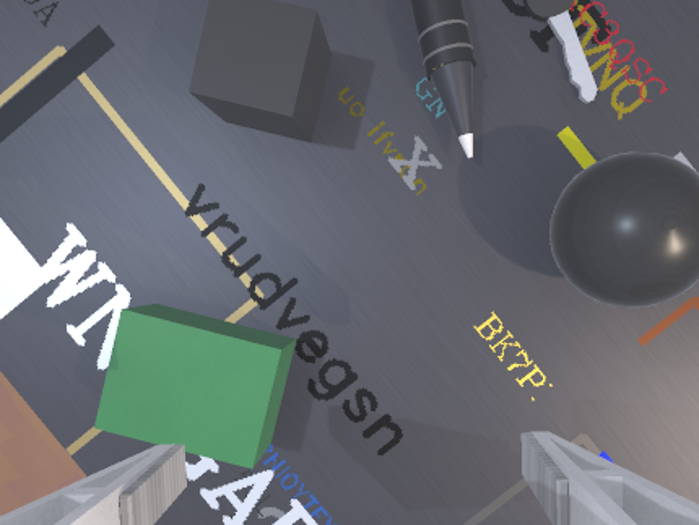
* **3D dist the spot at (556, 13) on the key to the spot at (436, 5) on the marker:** 0.047 m
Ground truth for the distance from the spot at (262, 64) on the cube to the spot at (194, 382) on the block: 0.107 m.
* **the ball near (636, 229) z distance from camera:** 0.136 m
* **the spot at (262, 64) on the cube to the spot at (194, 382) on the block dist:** 0.107 m
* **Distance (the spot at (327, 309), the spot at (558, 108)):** 0.116 m
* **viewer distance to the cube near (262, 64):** 0.163 m
